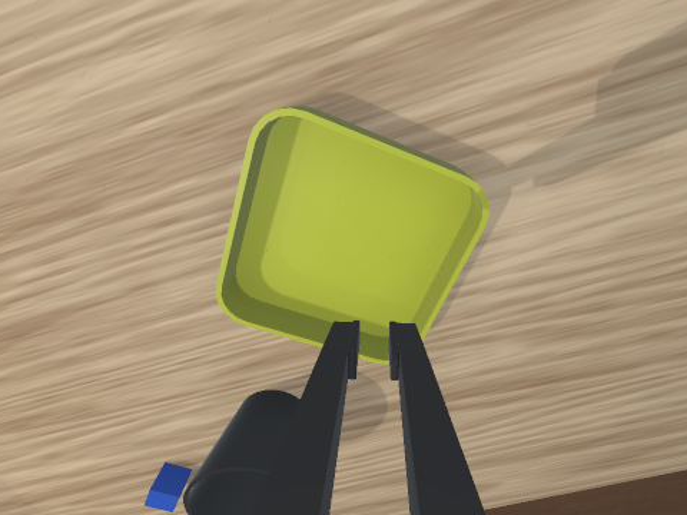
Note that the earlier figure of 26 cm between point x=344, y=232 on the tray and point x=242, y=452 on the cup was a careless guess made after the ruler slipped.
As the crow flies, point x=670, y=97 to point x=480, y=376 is 22.9 cm.
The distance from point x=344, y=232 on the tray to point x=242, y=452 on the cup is 16.1 cm.
